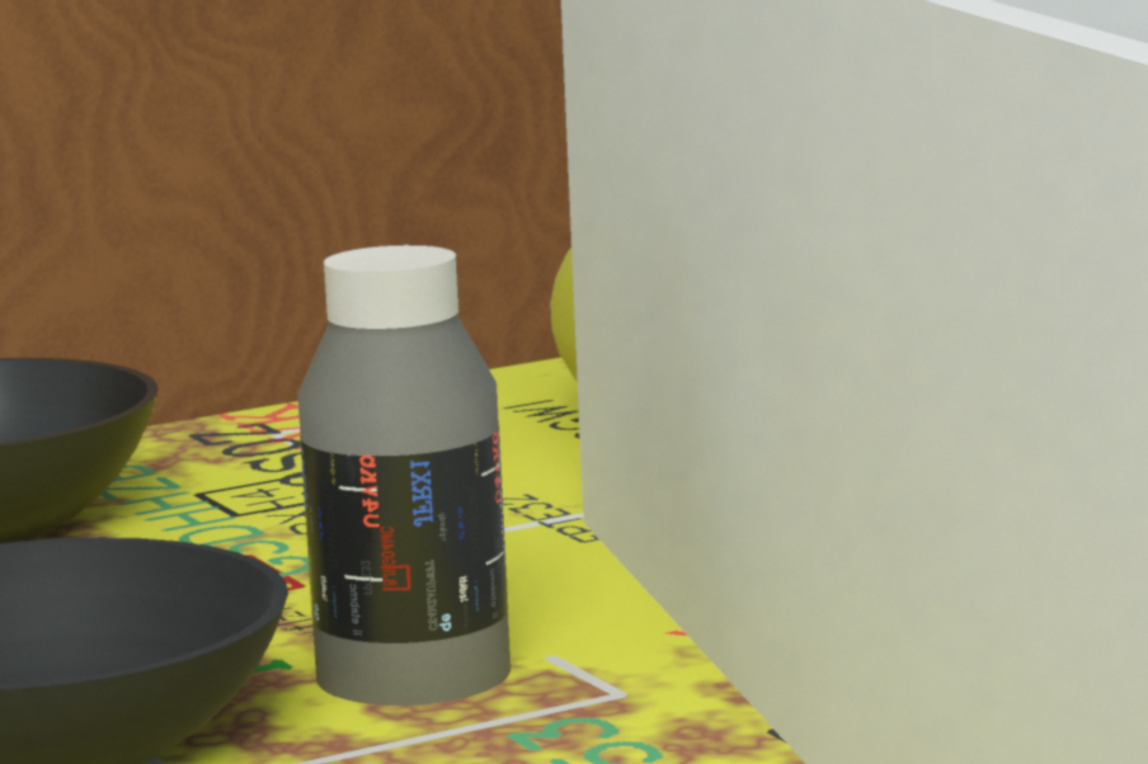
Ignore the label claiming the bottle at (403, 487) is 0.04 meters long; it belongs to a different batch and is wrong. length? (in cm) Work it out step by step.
Distance ~ 72.1 cm
Edges: (389, 246), (414, 705)
Span in pixels = sqrt((414 - 389)**2 + (705 - 246)**2) = 460 px
Focal length ~ 3150 px
Physical span = distance * span in pixels / focal length = 72.1 * 460 / 3150 = 10.5 cm
